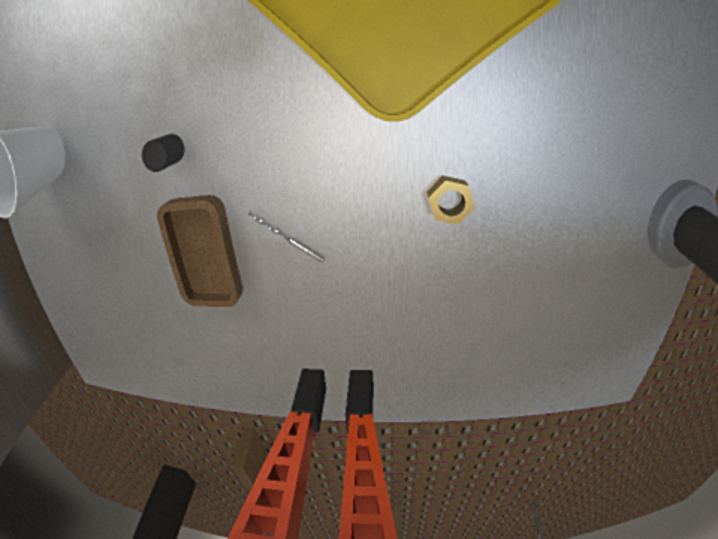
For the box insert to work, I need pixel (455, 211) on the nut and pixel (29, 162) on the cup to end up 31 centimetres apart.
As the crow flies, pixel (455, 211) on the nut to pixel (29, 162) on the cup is 38.7 centimetres.
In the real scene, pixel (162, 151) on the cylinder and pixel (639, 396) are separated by 256.8 centimetres, point to point.
